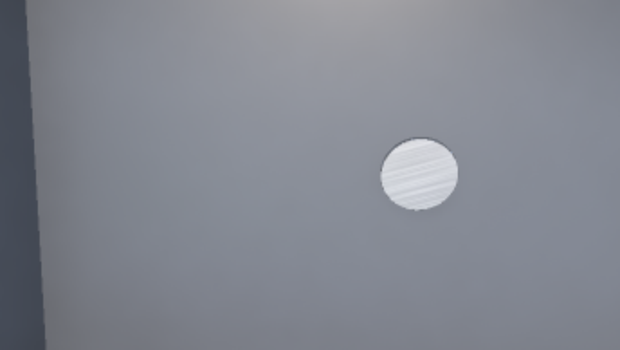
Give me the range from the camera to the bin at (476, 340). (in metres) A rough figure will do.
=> The camera is 0.3 m from the bin at (476, 340).
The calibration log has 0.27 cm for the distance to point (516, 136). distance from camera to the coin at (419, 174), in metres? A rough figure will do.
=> Approximately 0.27 m.
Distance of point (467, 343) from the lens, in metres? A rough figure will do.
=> 0.3 m from the camera.
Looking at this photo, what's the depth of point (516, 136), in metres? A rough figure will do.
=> That 0.27 cm doesn't fit this picture. I'd estimate 0.27 m.
